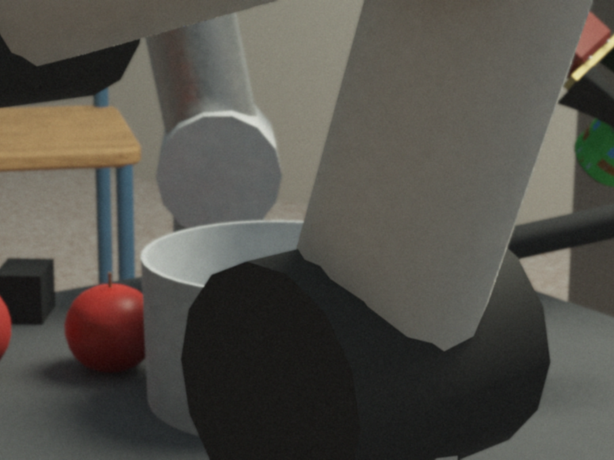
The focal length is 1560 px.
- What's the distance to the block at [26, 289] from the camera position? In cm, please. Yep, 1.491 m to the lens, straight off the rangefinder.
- 149.1 cm.
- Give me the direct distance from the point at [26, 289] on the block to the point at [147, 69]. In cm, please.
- 418.8 cm.
